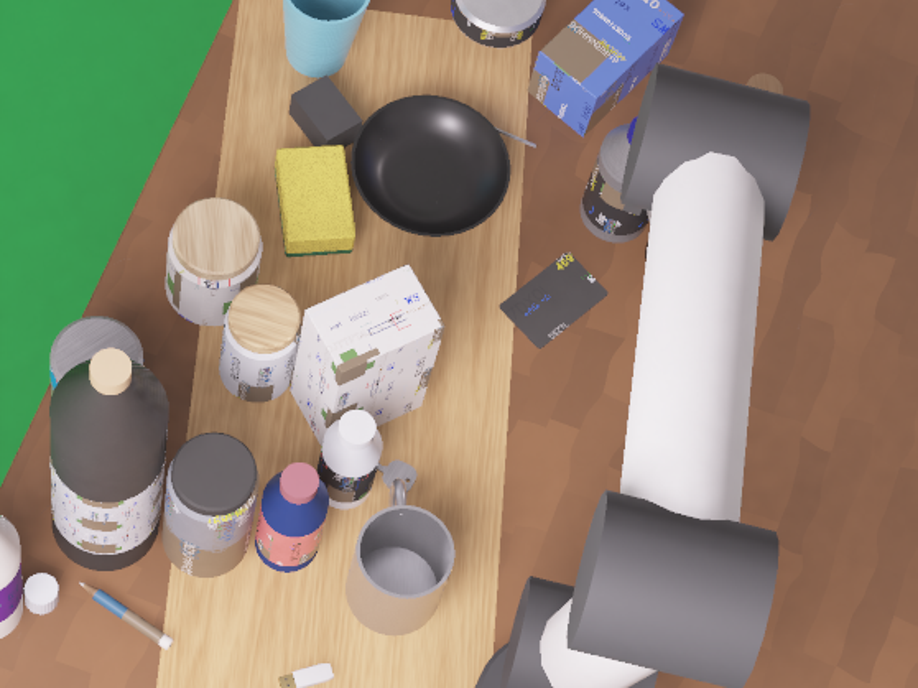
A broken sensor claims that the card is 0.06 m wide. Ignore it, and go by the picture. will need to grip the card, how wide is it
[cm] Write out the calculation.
Distance ≈ 233.1 cm
Endpoints: (535, 277), (571, 322)
Size in pixels = √((571 − 535)² + (322 − 277)²) = 58 px
Focal length ≈ 2650 px
Physical size = distance × size in pixels ÷ focal length = 233.1 × 58 ÷ 2650 = 5.1 cm
